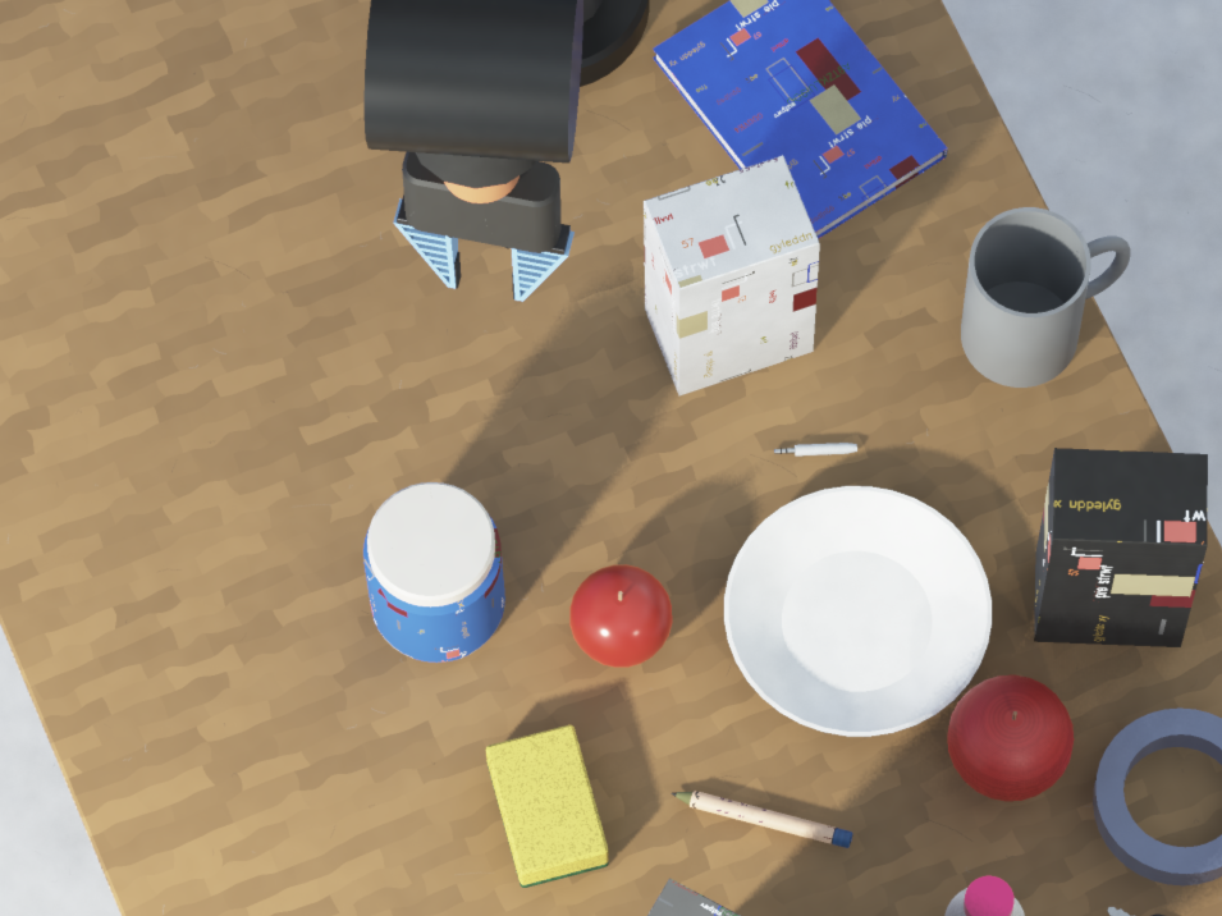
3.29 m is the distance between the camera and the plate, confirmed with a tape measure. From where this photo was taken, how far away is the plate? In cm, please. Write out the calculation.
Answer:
Depth ≈ 329.0 cm, as given
So the depth is 329.0 cm.
